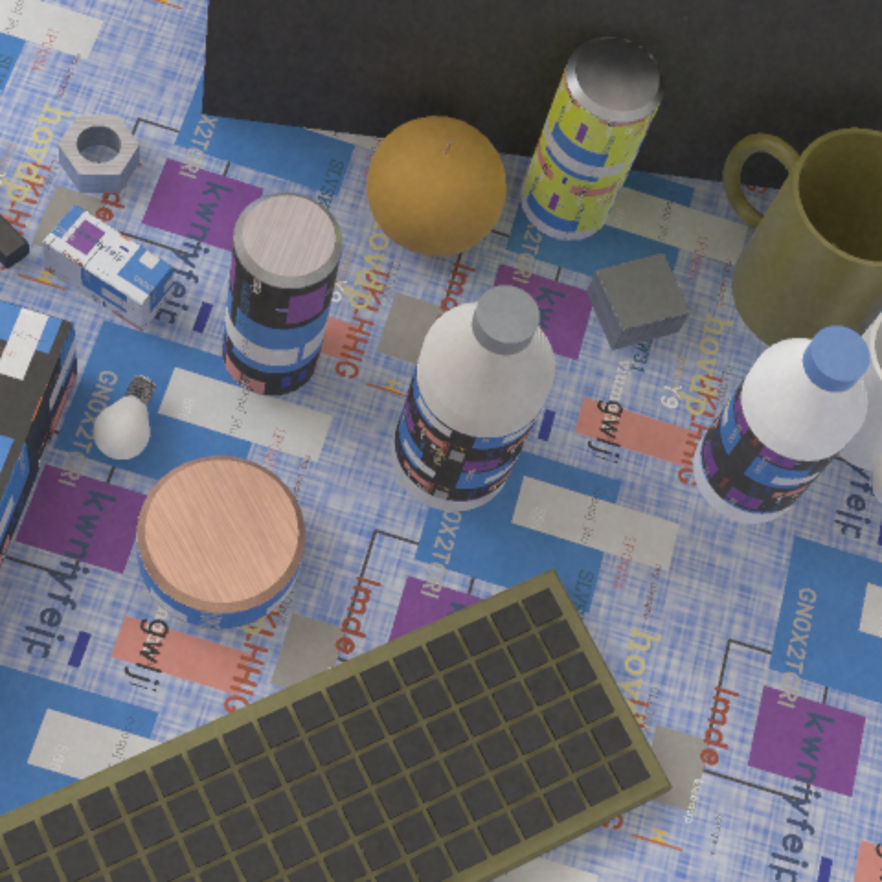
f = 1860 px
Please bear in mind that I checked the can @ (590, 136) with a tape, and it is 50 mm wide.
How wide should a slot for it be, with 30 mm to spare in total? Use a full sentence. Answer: That would be 80 mm.
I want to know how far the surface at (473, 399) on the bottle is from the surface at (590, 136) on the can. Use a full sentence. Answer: Going straight from the surface at (473, 399) on the bottle to the surface at (590, 136) on the can covers 178 mm.
